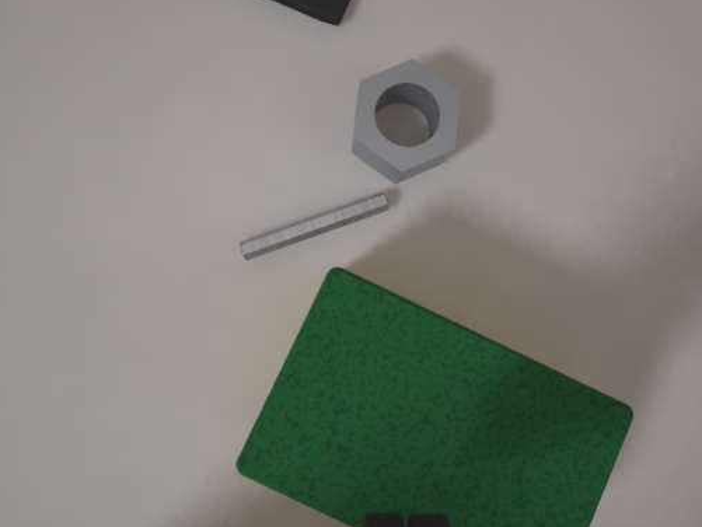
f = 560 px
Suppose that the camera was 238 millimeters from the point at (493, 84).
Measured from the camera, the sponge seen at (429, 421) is 175 millimeters away.
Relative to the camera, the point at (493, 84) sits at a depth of 238 millimeters.
